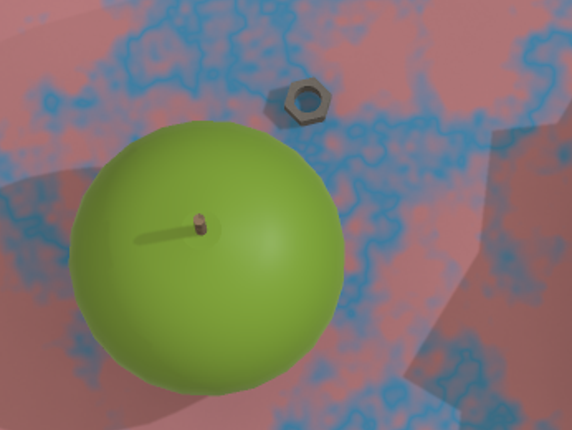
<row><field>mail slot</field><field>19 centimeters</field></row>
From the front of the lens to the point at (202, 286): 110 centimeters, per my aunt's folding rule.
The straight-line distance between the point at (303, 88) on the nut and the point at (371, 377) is 9.5 centimeters.
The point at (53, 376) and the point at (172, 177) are 9.6 centimeters apart.
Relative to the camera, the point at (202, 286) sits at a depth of 110 centimeters.
